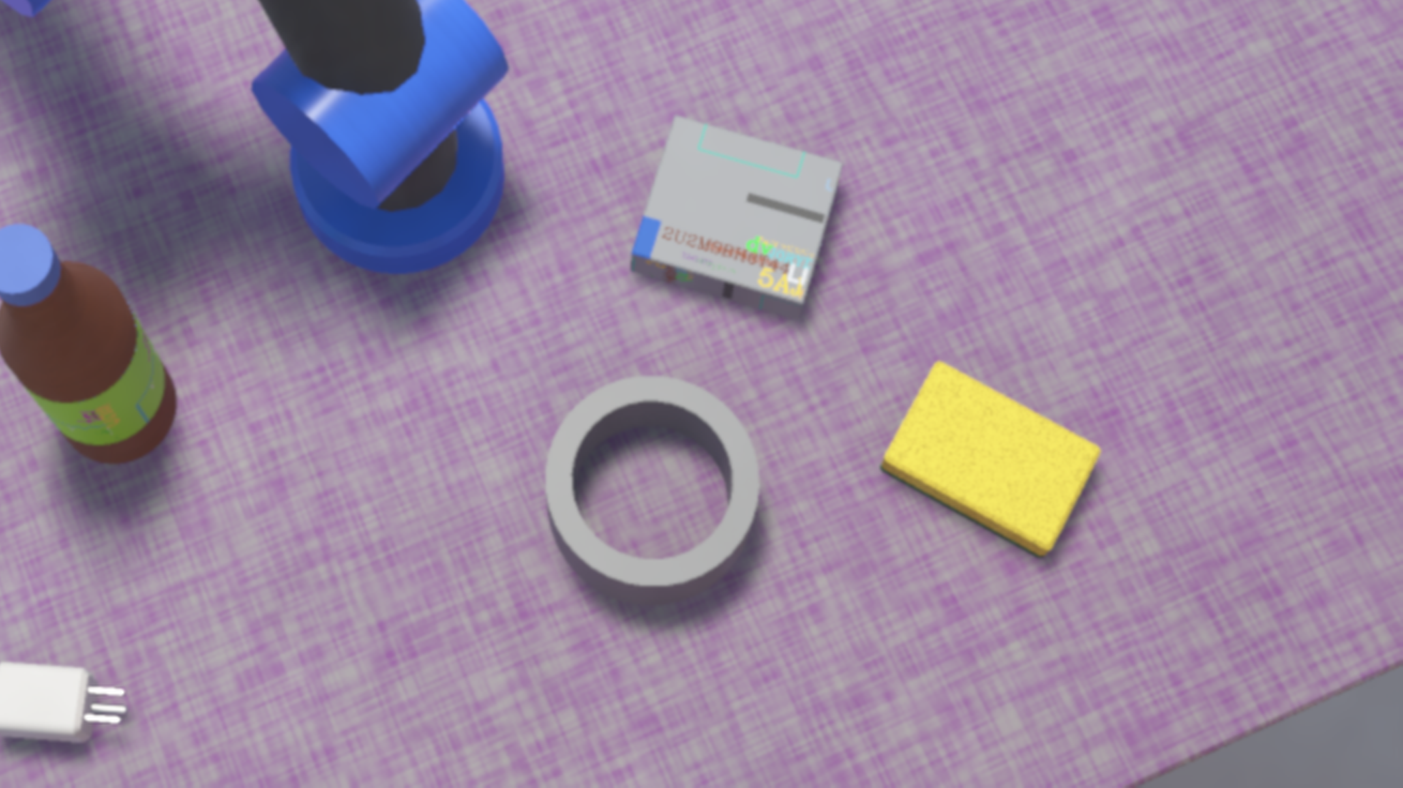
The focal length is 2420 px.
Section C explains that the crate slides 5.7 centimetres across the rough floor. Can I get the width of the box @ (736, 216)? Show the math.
Depth: about 120.5 cm
Edge pixels: (651, 192), (820, 241)
Size in pixels = sqrt((820 - 651)^2 + (241 - 192)^2) = 176 px
Physical size = depth * size in pixels / focal length = 120.5 * 176 / 2420 = 8.8 cm
